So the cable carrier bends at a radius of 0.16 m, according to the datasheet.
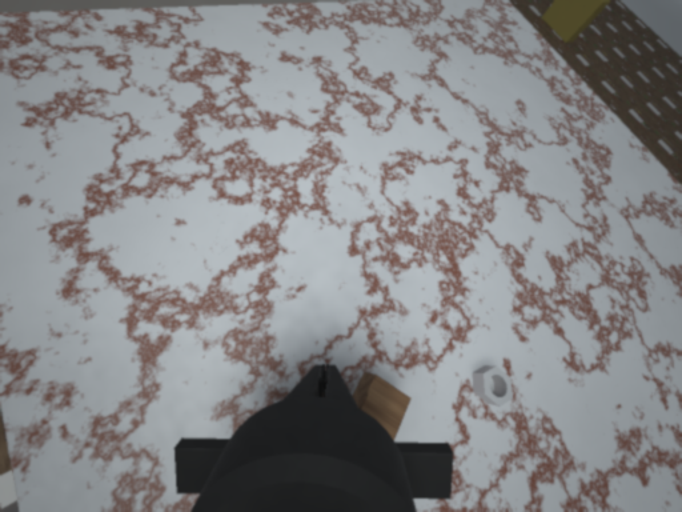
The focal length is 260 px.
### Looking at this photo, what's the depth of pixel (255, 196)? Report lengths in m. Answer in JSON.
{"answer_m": 0.233}

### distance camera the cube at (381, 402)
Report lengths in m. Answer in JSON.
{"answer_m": 0.169}

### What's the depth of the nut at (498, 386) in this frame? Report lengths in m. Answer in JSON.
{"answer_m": 0.216}

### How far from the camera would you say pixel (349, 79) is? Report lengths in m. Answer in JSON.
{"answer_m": 0.317}

